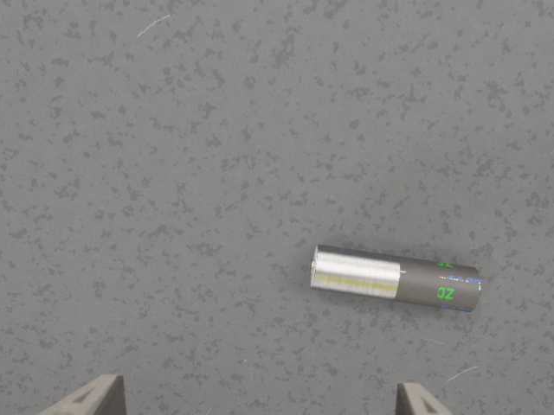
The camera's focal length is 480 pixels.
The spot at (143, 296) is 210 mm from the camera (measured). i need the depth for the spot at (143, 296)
210 mm
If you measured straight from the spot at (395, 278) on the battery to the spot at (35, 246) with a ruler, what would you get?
150 mm
